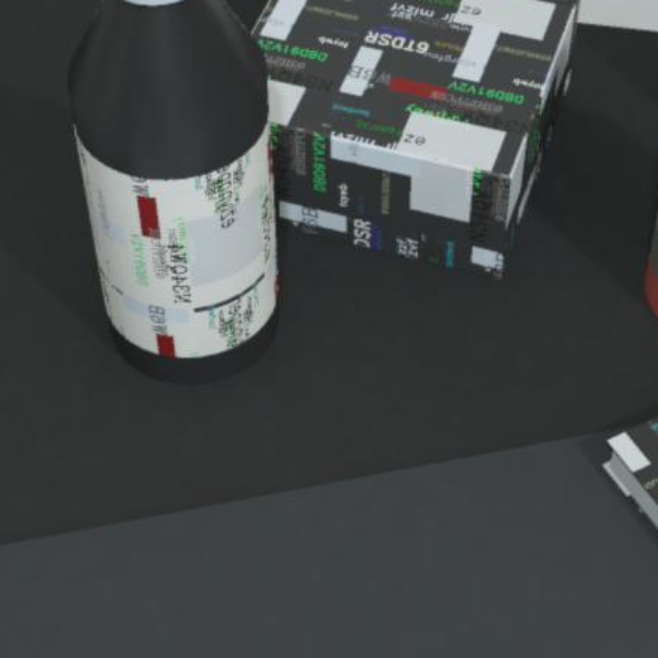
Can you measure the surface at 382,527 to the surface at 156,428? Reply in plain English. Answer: In the real scene, the surface at 382,527 and the surface at 156,428 are separated by 85 mm, point to point.
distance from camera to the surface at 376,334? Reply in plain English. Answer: The z-distance from the camera to the surface at 376,334 is 568 mm.
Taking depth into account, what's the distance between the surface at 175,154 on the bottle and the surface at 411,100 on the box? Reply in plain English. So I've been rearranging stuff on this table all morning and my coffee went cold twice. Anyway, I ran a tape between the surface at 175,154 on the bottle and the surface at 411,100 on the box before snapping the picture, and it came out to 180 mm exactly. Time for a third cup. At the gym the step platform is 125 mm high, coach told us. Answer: From the surface at 175,154 on the bottle to the surface at 411,100 on the box it is 180 mm.
